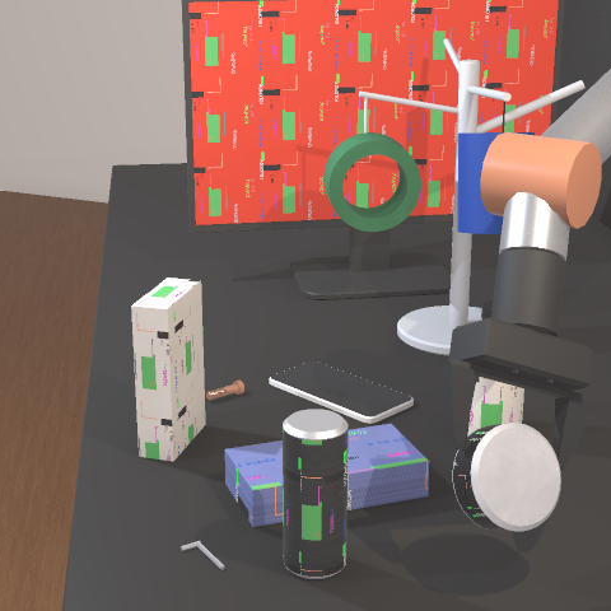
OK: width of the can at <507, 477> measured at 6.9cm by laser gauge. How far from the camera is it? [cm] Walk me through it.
Real size ≈ 6.9 cm (your figure)
Edges: (453, 483), (561, 472)
Size in the image = √((561 - 453)² + (483 - 472)²) = 109 px
Focal length ≈ 1220 px
Depth = focal length · real size / size in the image = 1220 · 6.9 / 109 = 77.2 cm
